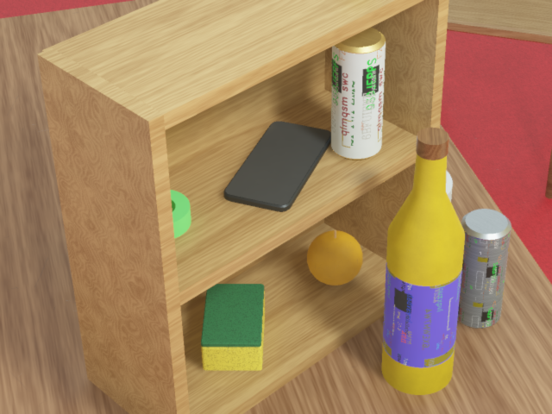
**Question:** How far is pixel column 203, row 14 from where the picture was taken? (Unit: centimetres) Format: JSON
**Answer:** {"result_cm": 113.1}

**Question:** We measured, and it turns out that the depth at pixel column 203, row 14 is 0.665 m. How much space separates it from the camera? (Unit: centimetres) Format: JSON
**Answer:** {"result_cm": 66.5}

